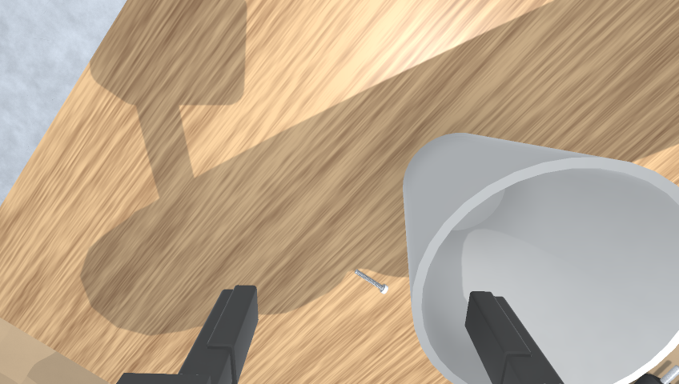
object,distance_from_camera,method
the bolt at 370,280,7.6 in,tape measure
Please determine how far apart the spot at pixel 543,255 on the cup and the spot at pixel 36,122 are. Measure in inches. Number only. 44.7
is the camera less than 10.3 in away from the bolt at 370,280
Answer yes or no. Yes
